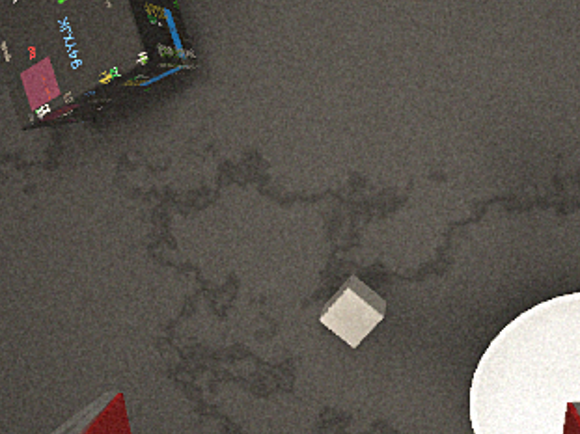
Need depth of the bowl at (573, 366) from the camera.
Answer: roughly 0.244m
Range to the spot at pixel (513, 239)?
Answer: roughly 0.243m
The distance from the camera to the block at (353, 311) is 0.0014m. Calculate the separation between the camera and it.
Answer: It looks closer to 0.244m, so I'd double-check that 0.0014m.
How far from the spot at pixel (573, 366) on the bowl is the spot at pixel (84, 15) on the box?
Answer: roughly 0.257m
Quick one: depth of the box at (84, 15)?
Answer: roughly 0.207m
